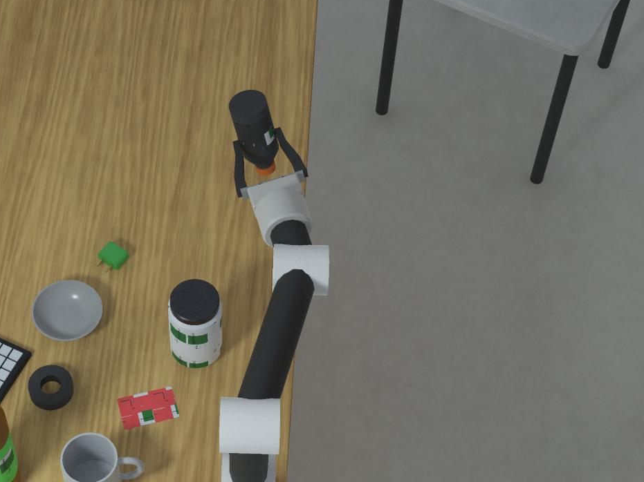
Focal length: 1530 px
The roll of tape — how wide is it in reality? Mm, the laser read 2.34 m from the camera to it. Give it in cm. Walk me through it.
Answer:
Depth = 234.0 cm, as given
Opposite edges: (29, 392), (72, 382)
Apparent span = sqrt((72 - 29)^2 + (392 - 382)^2) = 44 px
Real span = depth * apparent span / focal length = 234.0 * 44 / 1530 = 6.7 cm
